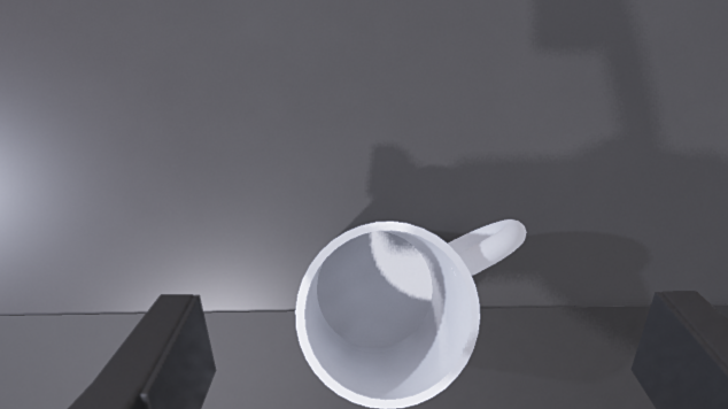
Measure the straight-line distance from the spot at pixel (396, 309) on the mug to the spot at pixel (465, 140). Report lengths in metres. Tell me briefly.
I get 0.099 m.

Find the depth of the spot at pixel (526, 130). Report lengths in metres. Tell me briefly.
That's 0.264 m.

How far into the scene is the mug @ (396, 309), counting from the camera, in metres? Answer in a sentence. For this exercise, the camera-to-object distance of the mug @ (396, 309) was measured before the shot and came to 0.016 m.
About 0.248 m, going by the photo. Is 0.016 m a typo?

